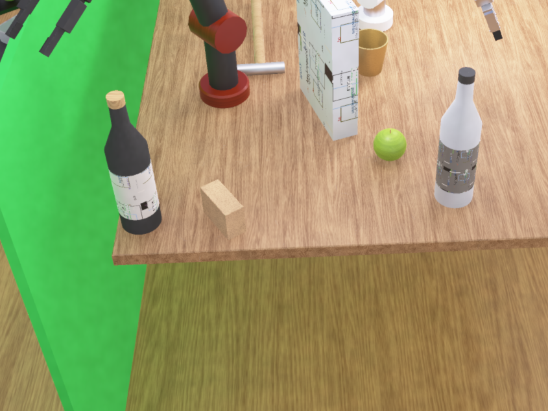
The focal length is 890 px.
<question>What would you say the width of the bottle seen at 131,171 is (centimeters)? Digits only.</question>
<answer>7</answer>
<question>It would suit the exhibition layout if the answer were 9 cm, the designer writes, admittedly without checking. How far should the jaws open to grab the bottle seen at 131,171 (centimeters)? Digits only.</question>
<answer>7</answer>
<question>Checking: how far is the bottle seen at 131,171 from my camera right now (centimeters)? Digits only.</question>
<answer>158</answer>
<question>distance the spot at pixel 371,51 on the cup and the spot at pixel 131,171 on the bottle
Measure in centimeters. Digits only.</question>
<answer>66</answer>
